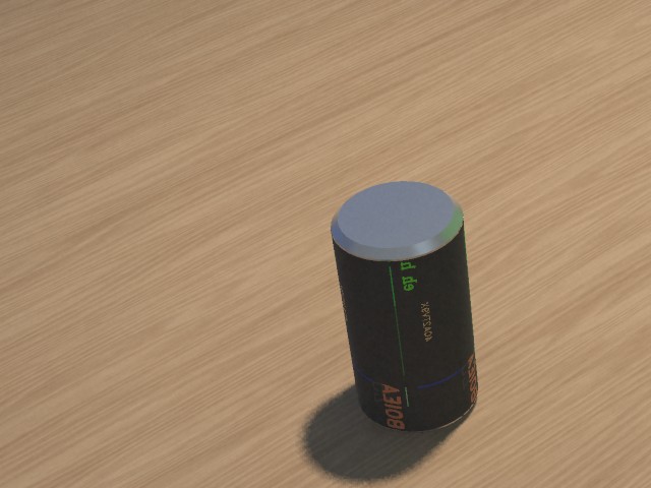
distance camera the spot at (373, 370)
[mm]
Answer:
about 661 mm
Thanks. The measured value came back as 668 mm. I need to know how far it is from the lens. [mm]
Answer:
668 mm
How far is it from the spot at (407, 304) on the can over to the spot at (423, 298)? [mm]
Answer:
about 9 mm
